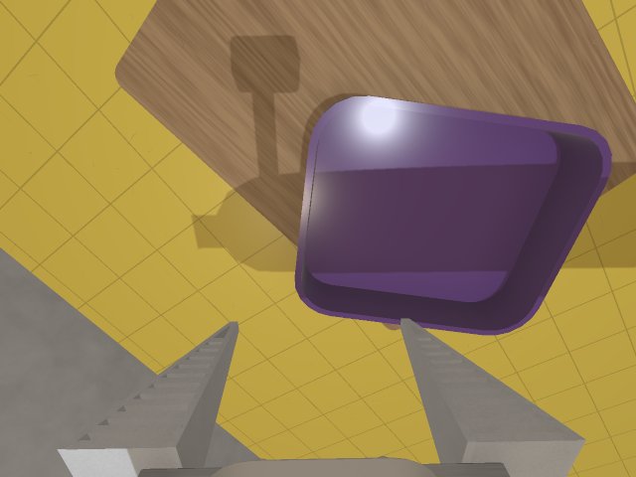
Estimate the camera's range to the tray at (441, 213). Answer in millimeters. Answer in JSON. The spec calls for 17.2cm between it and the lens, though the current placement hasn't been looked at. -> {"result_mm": 252}
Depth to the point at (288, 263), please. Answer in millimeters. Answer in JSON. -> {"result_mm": 282}
